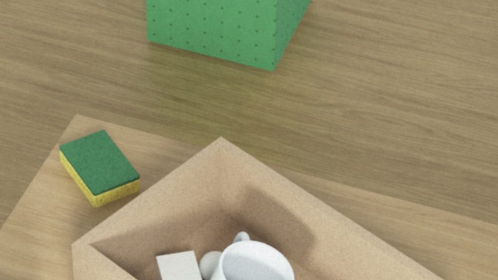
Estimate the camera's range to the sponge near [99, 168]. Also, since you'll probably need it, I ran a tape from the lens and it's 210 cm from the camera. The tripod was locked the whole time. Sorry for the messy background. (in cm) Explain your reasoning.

Distance from the camera ≈ 210.0 cm (from the question)
There's nothing to calculate: the depth is 210.0 cm.
